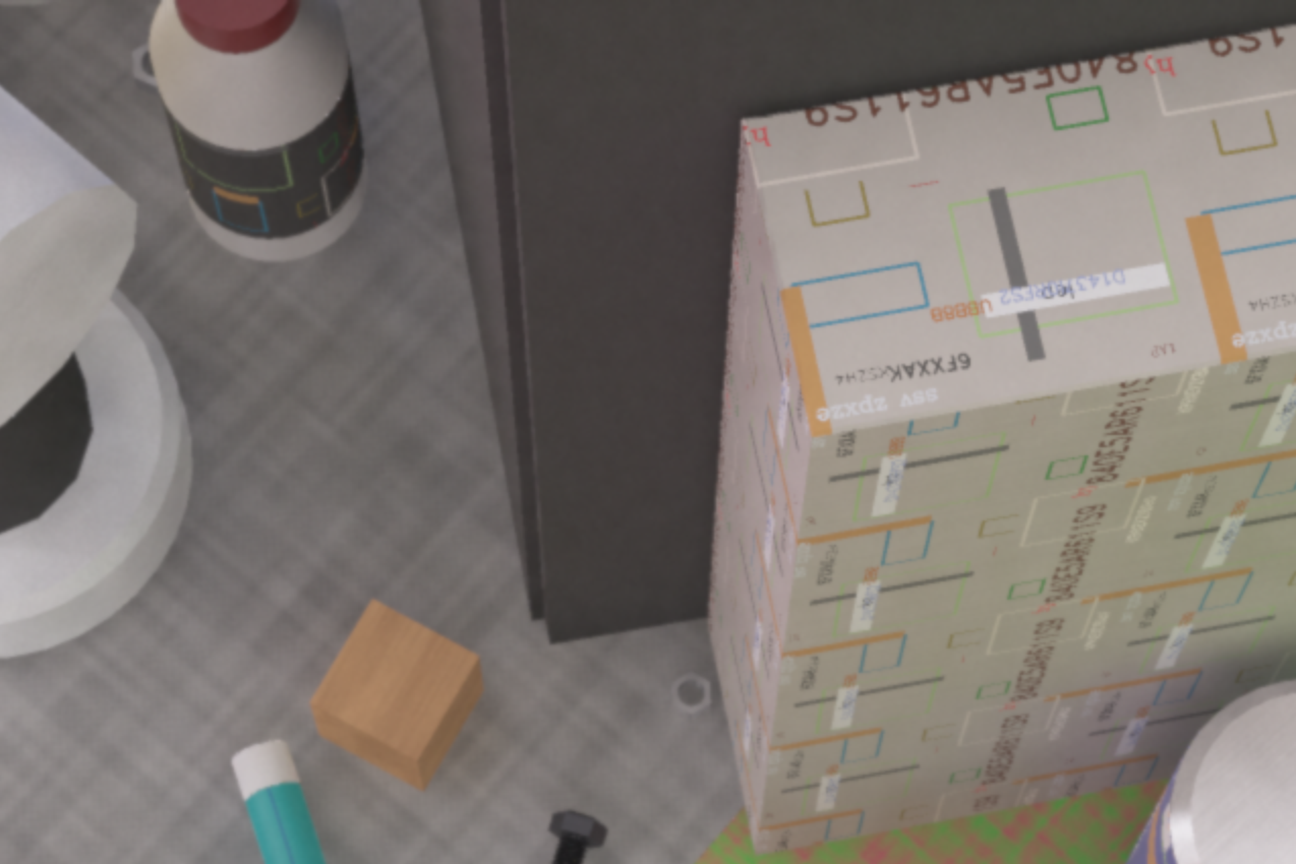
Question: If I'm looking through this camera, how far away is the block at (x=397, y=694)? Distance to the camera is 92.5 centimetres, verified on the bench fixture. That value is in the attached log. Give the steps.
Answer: Distance from the camera ≈ 92.5 cm, as given
There's nothing to calculate: the depth is 92.5 cm.
